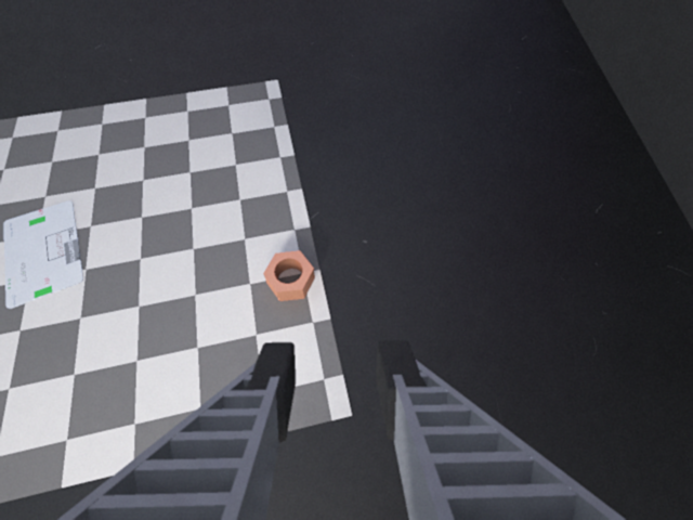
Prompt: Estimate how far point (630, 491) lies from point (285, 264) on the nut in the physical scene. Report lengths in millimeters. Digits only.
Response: 262

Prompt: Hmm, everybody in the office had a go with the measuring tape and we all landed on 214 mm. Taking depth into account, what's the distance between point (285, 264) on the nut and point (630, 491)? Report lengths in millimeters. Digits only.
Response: 214

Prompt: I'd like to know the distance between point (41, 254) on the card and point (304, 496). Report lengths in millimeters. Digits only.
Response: 222

